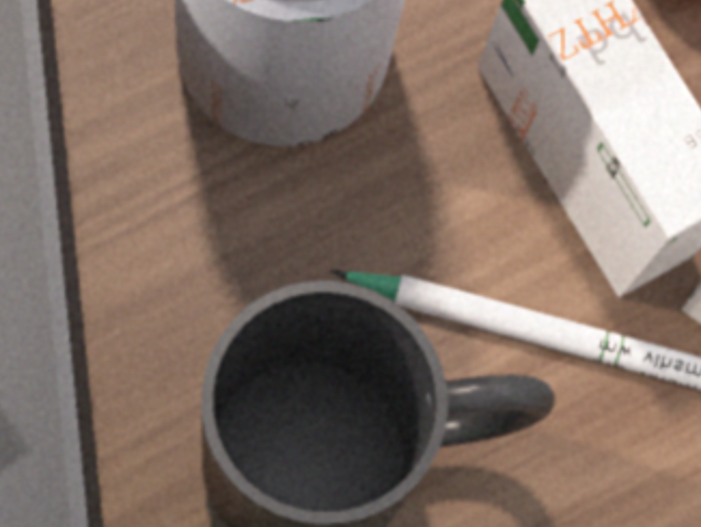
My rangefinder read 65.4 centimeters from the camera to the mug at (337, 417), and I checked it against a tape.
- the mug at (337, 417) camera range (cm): 65.4
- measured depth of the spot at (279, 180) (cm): 67.6
